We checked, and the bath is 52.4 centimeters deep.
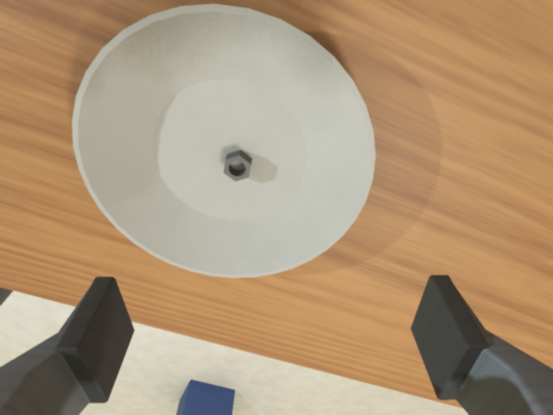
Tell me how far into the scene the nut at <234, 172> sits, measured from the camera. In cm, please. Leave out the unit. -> 21.8
